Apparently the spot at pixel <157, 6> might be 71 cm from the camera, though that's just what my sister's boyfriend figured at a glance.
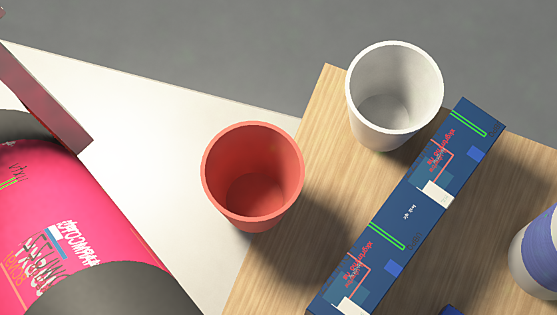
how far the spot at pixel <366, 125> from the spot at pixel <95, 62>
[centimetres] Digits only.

87.6

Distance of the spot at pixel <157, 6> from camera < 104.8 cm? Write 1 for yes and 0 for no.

0

